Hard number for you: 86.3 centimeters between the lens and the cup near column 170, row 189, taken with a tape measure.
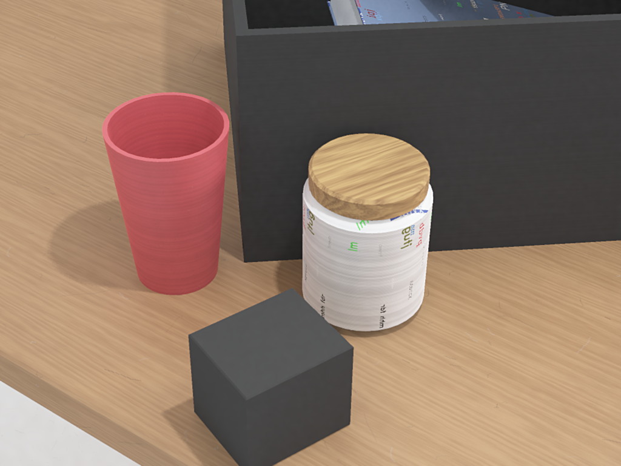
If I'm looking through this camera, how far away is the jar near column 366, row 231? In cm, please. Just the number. 84.1
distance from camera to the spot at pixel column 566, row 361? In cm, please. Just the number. 88.9
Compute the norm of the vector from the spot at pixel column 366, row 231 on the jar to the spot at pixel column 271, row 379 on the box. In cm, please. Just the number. 14.5
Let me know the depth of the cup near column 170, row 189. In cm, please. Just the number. 86.3
